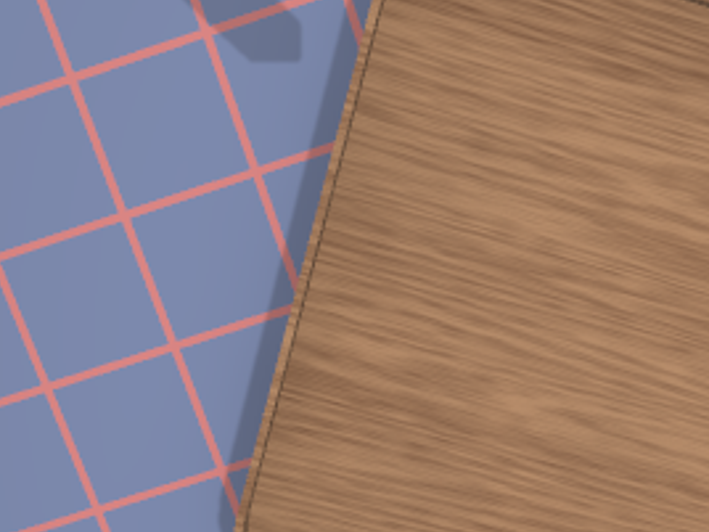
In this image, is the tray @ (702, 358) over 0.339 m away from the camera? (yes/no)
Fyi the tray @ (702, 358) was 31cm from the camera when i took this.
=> no
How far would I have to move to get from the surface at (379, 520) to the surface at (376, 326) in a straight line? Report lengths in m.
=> 0.049 m
